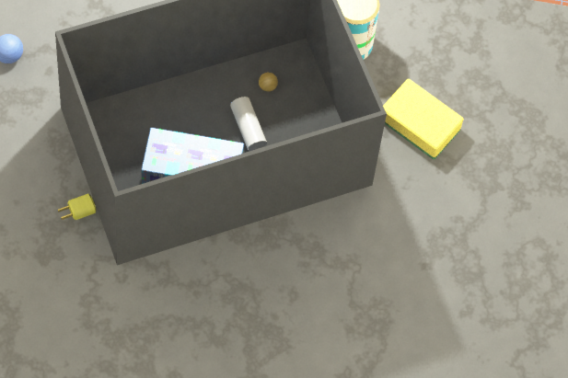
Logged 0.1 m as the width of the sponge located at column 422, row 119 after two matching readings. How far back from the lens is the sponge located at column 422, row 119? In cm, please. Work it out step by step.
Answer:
Actual size = 10.0 cm, as given
Endpoints: (406, 139), (436, 99)
Size in pixels = √((436 - 406)² + (139 - 99)²) = 50 px
Focal length ≈ 2210 px
Depth = focal length × actual size / size in pixels = 2210 × 10.0 / 50 = 442.0 cm
